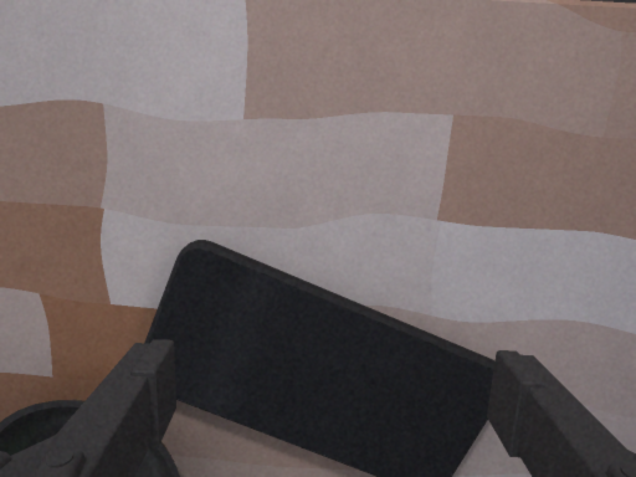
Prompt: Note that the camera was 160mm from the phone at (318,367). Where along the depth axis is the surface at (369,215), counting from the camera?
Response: 152mm.

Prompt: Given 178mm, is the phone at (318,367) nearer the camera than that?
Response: Yes.

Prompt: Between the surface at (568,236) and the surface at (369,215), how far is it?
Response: 63mm.

